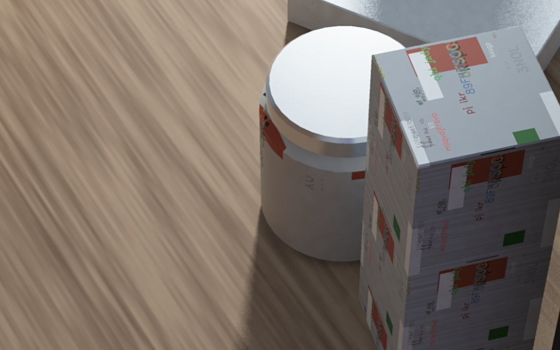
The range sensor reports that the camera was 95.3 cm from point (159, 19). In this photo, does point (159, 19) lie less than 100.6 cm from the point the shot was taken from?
Yes.
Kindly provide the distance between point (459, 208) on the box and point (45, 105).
30 cm.
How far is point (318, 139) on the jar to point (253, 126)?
12.8 cm.
